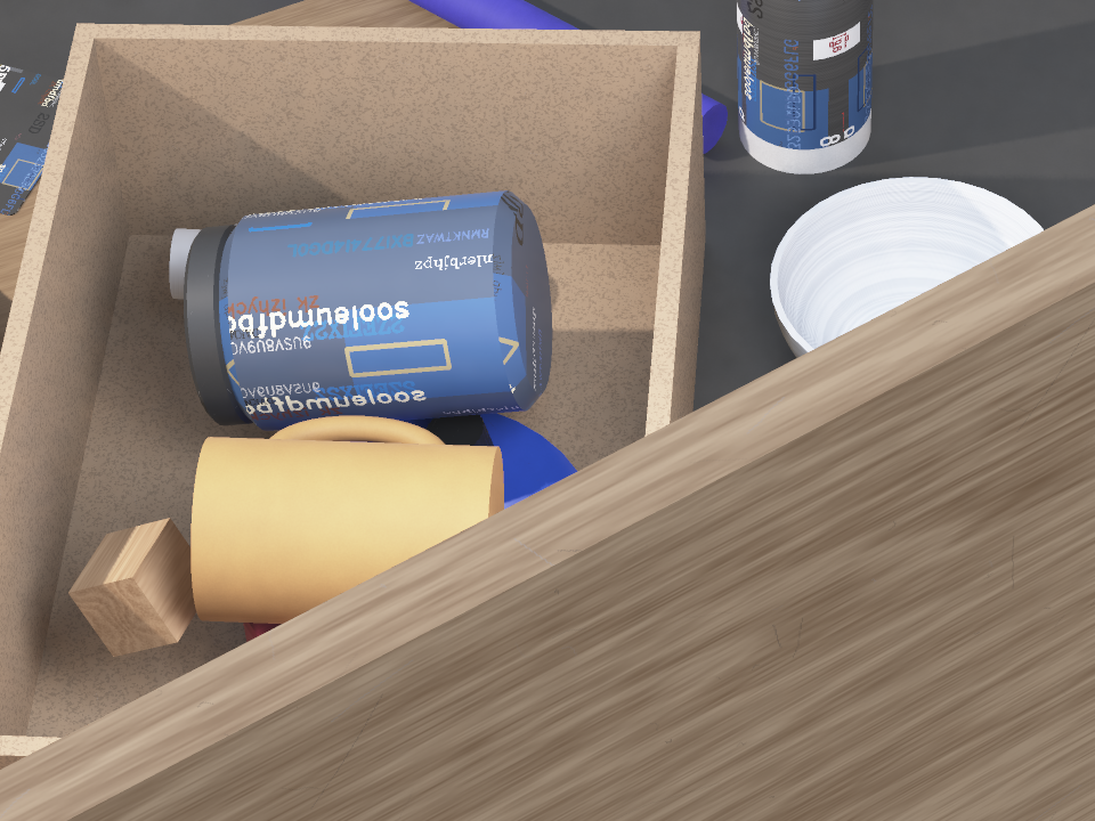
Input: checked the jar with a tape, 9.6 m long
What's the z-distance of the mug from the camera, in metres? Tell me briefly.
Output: Depth: 1.46 m.
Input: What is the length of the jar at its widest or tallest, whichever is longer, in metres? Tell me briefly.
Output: I think there's been a mix-up: it looks like 0.15 m, not 9.6 m.
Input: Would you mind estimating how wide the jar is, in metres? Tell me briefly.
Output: It's about 0.08 m across.
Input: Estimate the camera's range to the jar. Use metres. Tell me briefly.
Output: 1.54 m.
